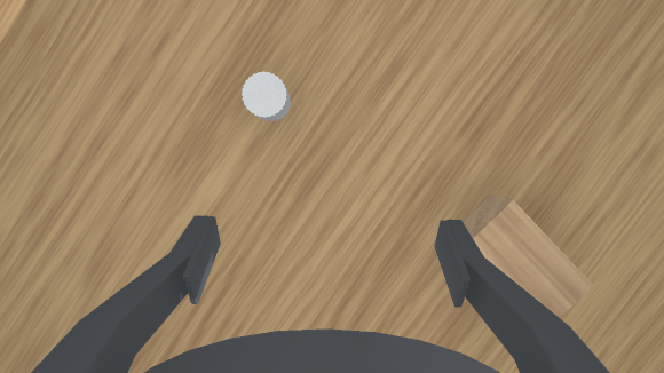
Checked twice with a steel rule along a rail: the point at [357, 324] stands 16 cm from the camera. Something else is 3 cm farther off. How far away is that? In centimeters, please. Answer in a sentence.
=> That would be 19 cm.
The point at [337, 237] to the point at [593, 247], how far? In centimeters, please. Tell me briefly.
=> 11 cm
